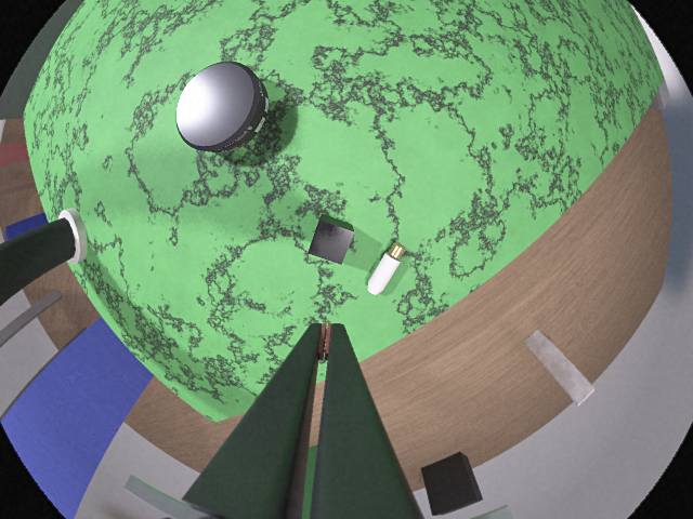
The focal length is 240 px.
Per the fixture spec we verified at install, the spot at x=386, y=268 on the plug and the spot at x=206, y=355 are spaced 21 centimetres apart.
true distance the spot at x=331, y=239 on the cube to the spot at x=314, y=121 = 8.4 centimetres
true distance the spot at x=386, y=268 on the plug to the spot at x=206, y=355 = 21 centimetres
